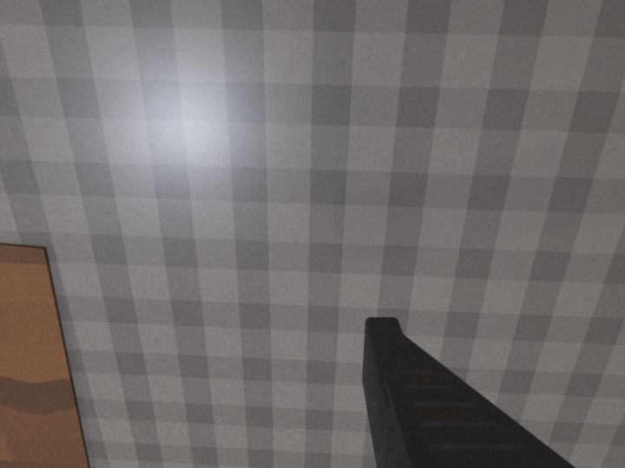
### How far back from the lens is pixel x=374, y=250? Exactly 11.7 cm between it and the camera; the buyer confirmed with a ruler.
11.7 cm

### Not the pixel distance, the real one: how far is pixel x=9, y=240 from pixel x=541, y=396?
17.2 cm

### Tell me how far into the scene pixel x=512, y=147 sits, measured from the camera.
10.4 cm

